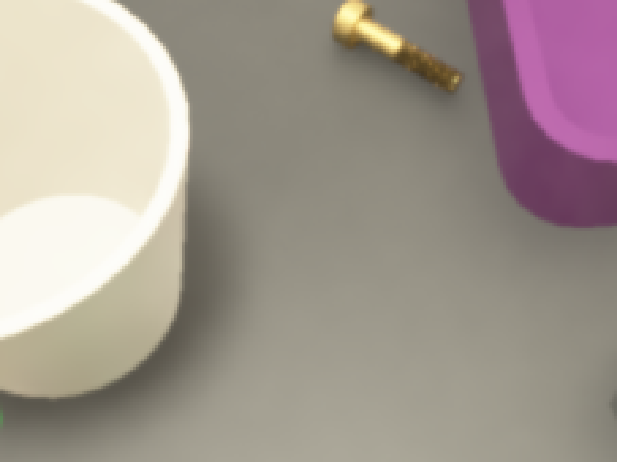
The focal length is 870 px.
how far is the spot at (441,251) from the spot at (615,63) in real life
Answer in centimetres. 9 centimetres
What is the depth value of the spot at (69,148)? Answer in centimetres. 23.9 centimetres
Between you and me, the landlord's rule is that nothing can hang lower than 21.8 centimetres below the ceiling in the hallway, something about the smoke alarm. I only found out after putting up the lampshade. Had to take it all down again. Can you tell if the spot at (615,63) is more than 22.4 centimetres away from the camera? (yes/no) yes
